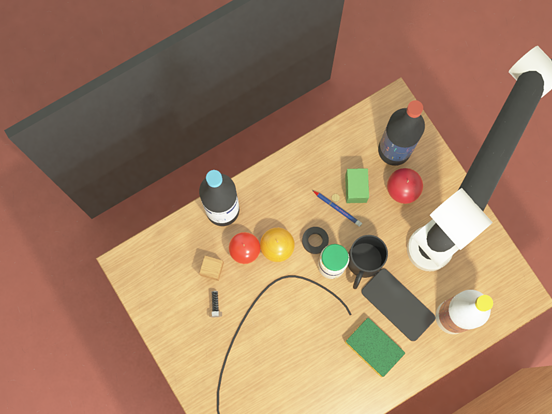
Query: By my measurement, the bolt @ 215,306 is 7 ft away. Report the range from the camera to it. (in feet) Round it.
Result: 7 ft
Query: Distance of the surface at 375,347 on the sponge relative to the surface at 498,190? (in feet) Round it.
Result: 3 ft
